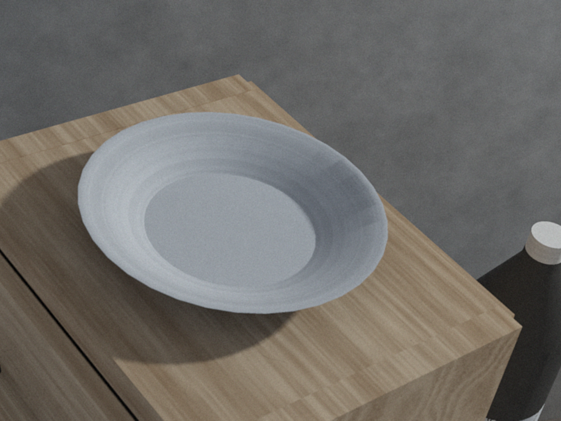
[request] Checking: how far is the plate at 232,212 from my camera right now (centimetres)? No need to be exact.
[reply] 69
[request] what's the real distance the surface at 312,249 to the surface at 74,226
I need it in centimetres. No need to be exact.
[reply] 13
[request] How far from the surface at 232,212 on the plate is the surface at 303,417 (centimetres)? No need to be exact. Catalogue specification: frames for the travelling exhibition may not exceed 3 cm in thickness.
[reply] 14
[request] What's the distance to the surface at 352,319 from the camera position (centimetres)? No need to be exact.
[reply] 65
